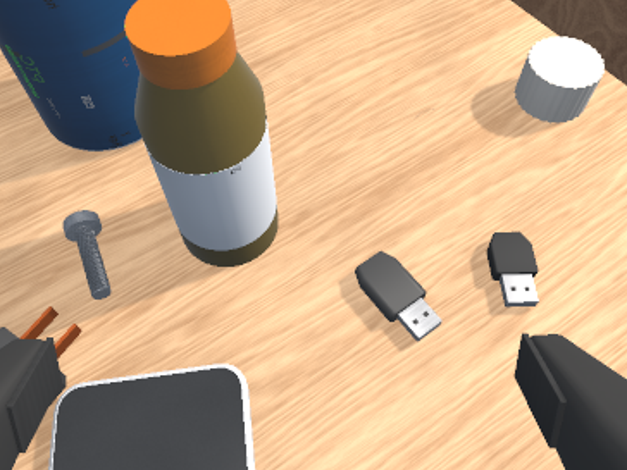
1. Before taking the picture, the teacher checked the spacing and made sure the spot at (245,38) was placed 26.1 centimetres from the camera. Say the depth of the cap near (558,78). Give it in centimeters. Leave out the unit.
22
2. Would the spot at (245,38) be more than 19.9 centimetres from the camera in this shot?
Yes.
